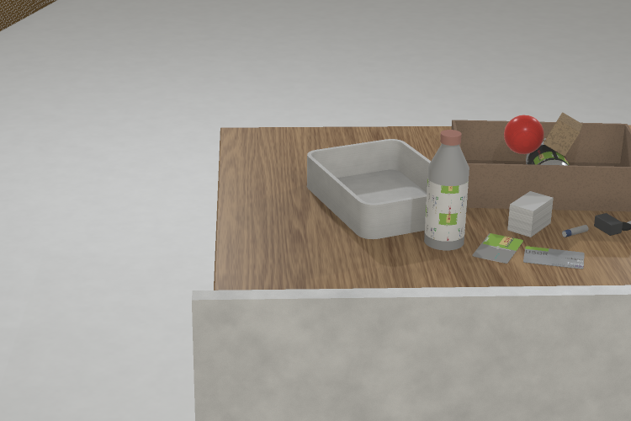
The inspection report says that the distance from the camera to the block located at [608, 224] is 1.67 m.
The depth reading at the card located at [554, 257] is 1.61 m.
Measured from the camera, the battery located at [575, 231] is 1.67 m away.
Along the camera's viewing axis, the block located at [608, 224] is 1.67 m out.
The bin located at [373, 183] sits 1.82 m from the camera.
